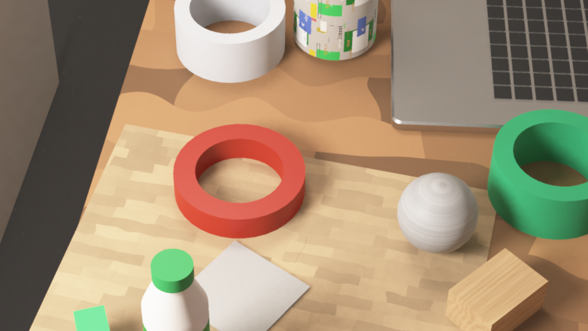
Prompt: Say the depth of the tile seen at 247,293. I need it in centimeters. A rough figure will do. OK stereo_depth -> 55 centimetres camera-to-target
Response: 55 centimetres

